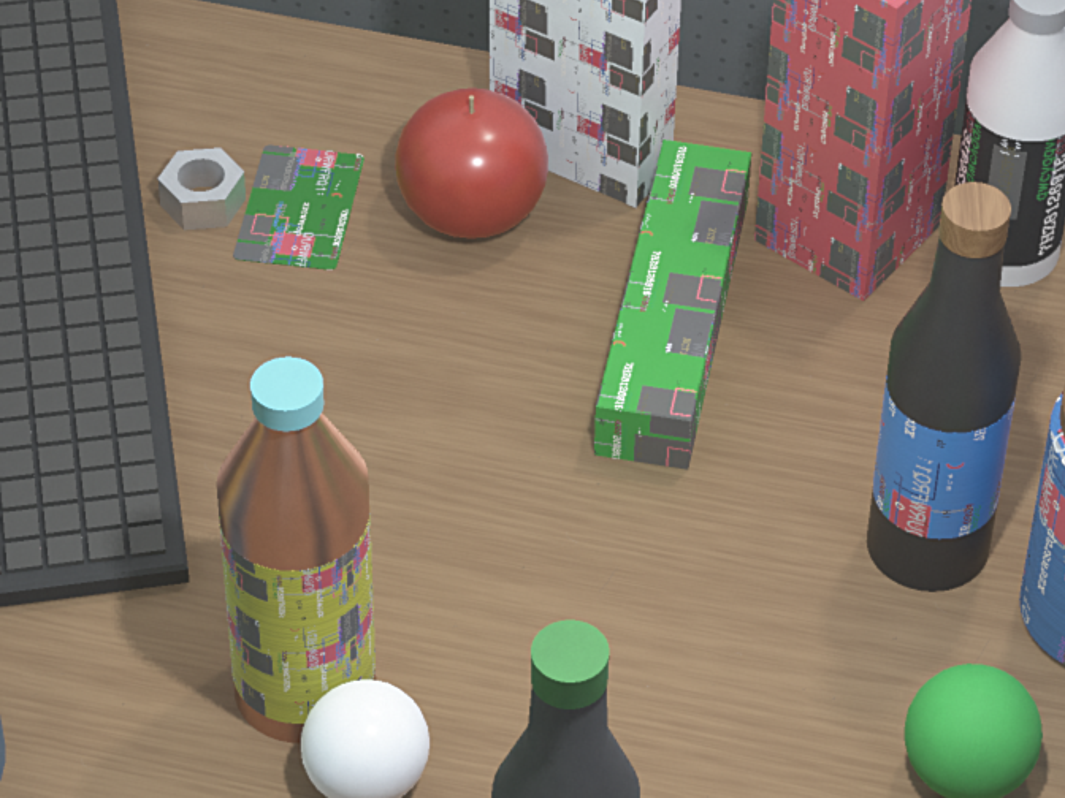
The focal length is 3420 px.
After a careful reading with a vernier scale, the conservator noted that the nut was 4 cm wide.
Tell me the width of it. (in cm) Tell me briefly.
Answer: 4 cm wide.
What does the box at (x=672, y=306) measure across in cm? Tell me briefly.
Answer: 5 cm
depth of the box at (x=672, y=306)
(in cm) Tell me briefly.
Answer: 156 cm from the camera.
